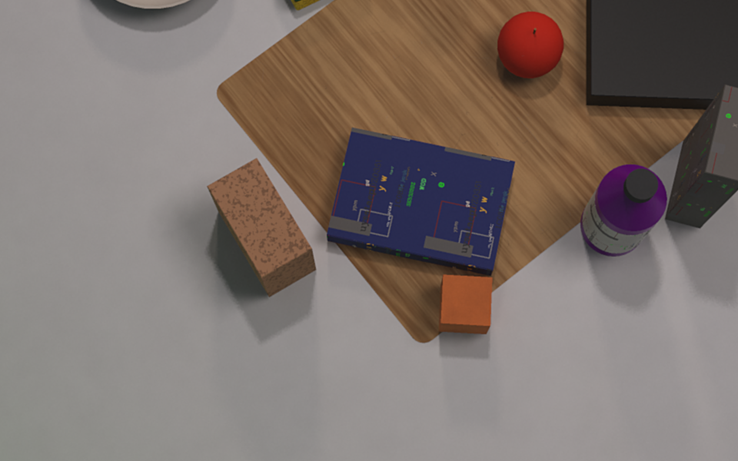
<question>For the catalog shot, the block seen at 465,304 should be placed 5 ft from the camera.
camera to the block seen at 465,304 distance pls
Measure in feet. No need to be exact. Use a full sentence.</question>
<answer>The block seen at 465,304 is at a depth of 4 ft.</answer>
